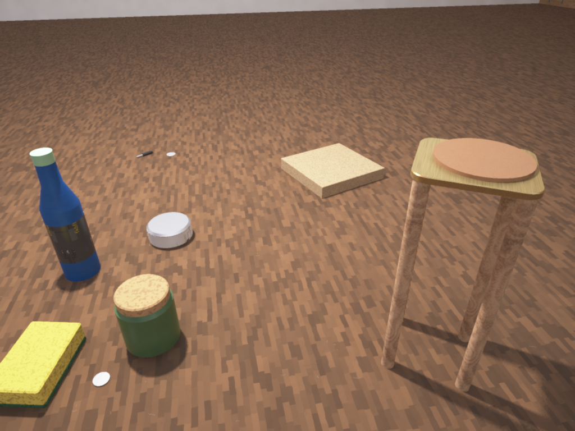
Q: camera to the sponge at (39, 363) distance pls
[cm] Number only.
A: 53.7
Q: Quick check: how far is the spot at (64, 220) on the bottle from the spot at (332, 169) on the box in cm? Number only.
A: 59.5
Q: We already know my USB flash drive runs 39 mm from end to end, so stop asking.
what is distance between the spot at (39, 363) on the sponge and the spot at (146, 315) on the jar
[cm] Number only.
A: 15
